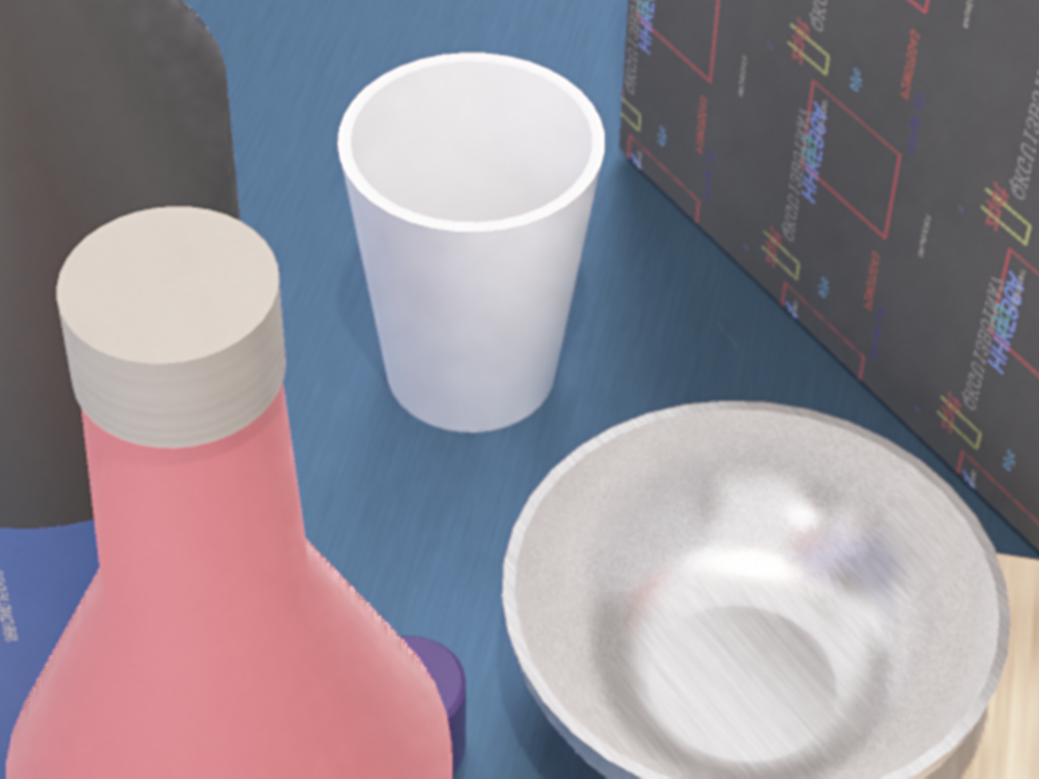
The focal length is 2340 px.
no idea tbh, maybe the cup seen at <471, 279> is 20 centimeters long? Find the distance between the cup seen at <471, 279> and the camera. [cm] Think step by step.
Physical span ≈ 11.0 cm
Opposite edges: (452, 55), (529, 415)
Span in pixels = √((529 − 452)² + (415 − 55)²) = 368 px
Depth = focal length × physical span ÷ span in pixels = 2340 × 11.0 ÷ 368 = 69.9 cm
